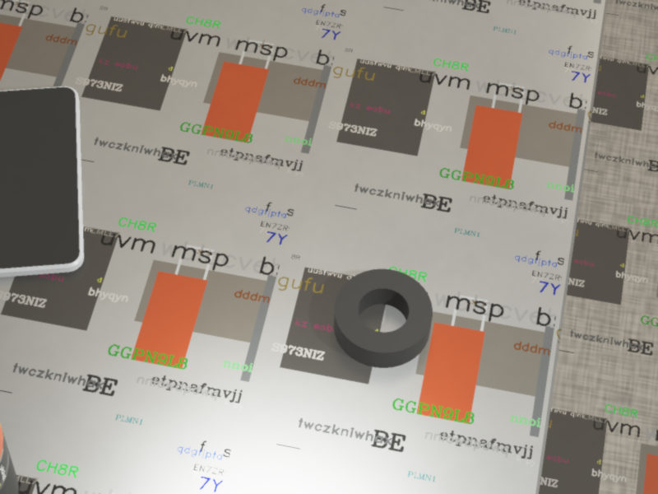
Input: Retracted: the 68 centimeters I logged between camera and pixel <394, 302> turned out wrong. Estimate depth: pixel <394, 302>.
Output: Approximately 101.8 centimeters.
